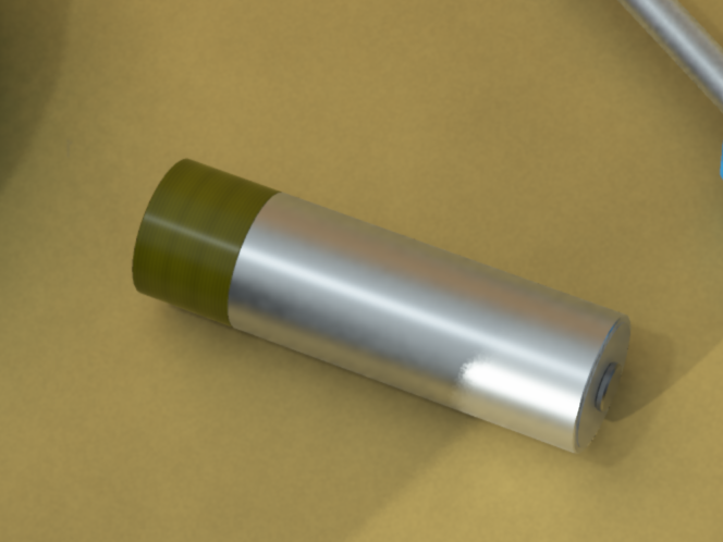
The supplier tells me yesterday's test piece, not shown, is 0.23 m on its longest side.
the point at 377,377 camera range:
0.535 m
